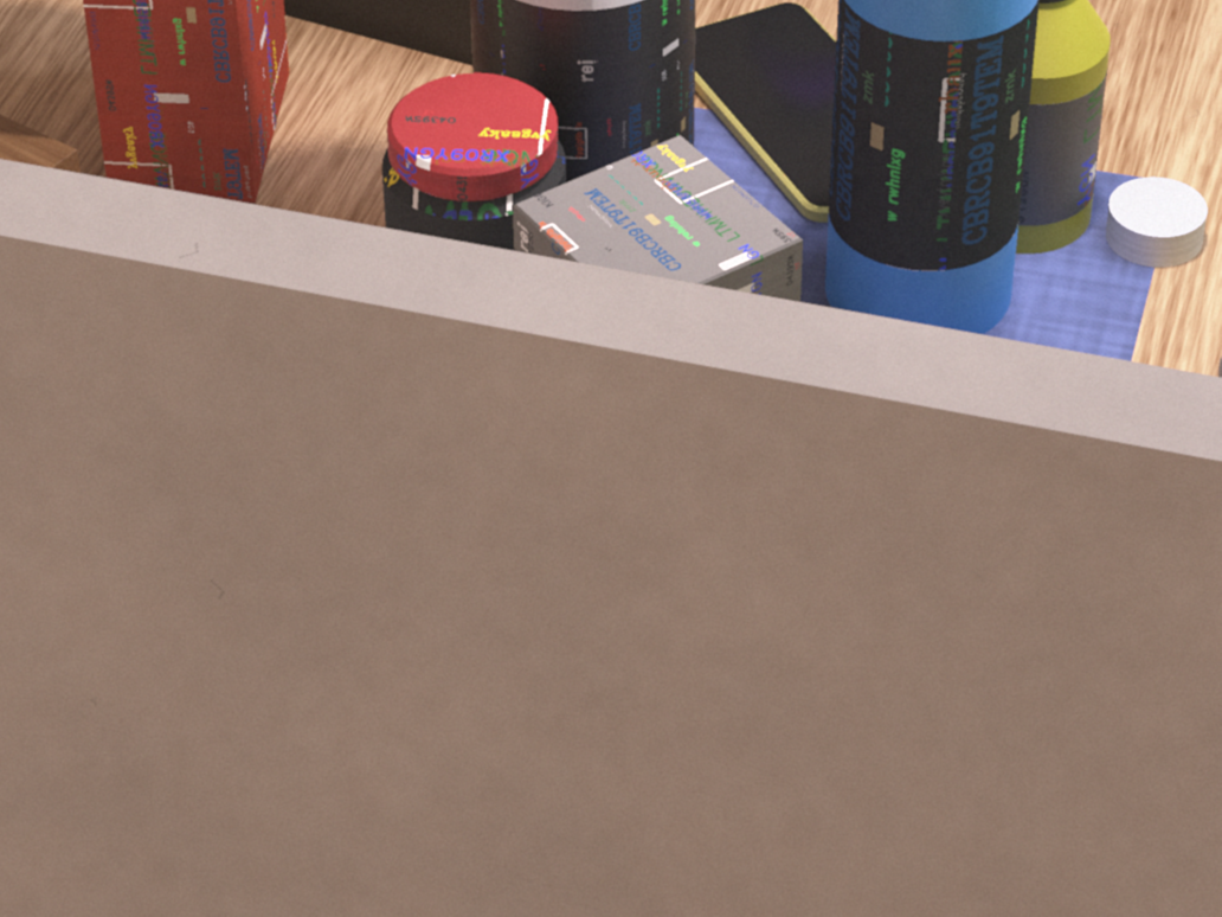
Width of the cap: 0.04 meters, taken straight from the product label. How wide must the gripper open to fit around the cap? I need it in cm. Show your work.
True span: about 4.0 cm (given)
Answer: 4.0 cm
